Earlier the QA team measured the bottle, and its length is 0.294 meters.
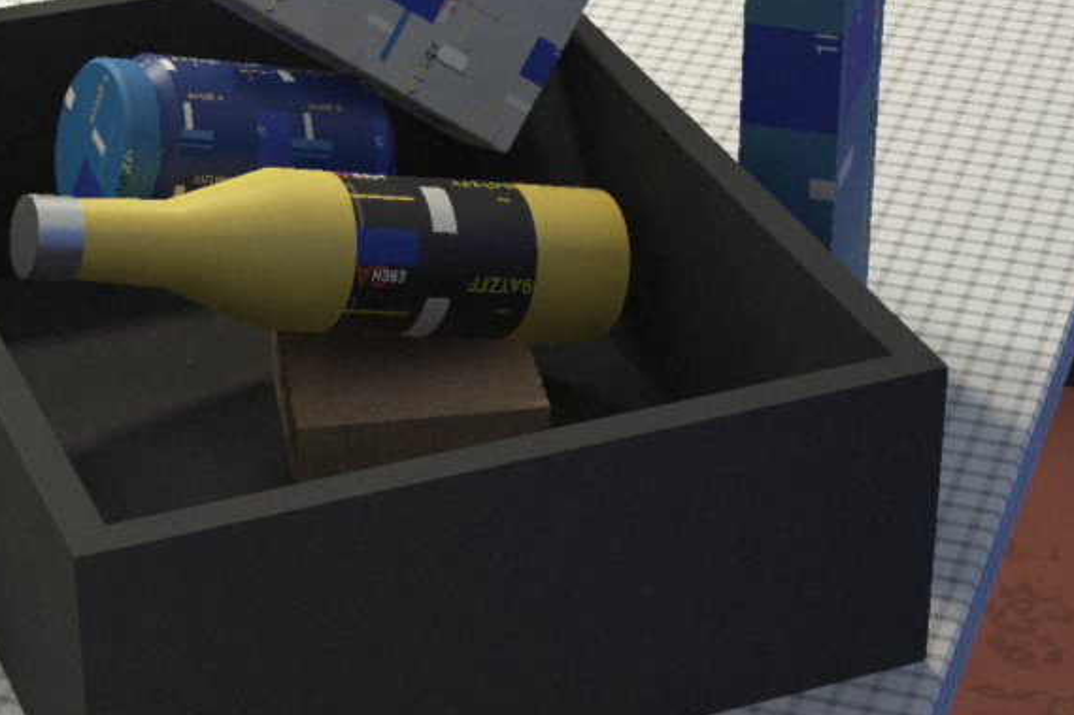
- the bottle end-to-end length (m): 0.294
